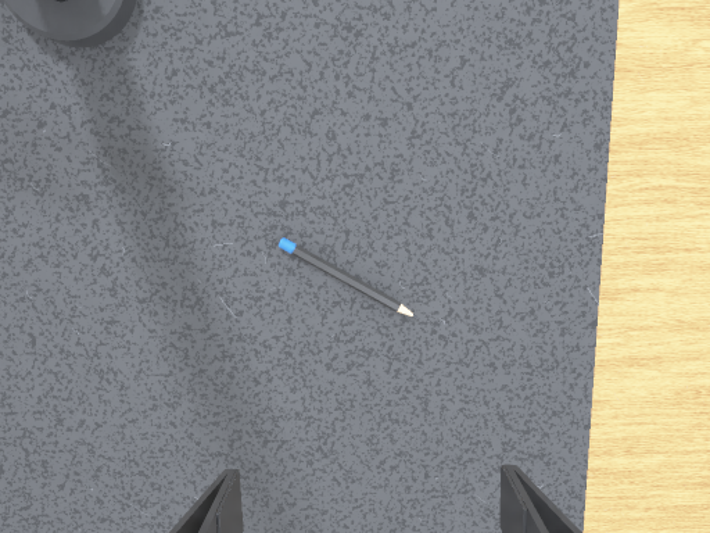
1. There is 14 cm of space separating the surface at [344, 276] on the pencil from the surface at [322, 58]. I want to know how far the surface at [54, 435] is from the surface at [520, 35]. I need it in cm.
Around 41.9 cm
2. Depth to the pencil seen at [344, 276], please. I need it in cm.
Around 31.2 cm
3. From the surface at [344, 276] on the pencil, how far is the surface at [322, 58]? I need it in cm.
14 cm
